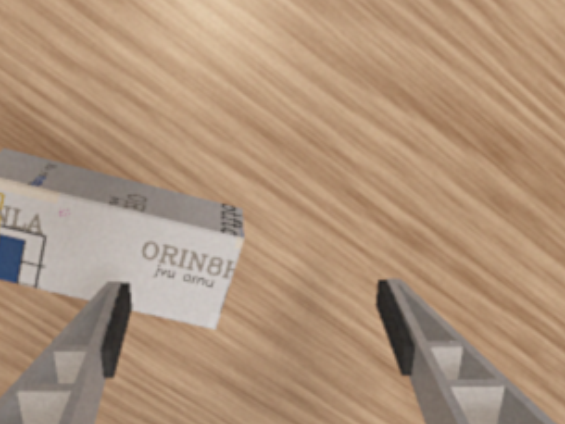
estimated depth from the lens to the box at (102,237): 18 cm
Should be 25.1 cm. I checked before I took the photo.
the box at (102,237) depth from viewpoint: 25.1 cm
